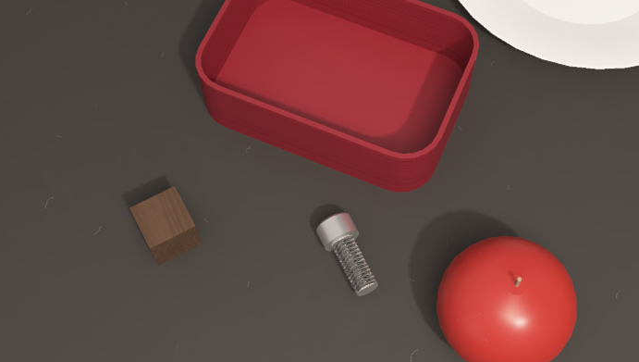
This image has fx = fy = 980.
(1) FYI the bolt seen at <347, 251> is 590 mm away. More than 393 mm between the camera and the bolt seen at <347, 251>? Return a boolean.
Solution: True
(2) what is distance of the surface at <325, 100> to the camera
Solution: 650 mm.
